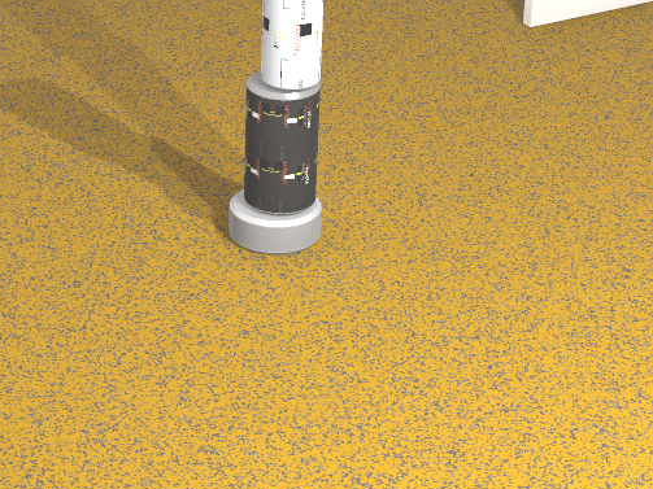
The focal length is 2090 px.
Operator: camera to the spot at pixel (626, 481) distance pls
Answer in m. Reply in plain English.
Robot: Somewhere near 1.6 m.
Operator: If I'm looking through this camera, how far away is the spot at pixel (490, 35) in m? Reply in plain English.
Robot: The depth is 2.38 m.
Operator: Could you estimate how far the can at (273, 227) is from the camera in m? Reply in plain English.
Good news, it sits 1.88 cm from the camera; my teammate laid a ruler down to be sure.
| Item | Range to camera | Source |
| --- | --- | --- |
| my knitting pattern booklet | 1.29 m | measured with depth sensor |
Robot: About 1.88 m, going by the photo. Is 1.88 cm a typo?
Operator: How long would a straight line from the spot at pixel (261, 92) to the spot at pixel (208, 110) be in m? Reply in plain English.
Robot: Straight line: 0.34 m.
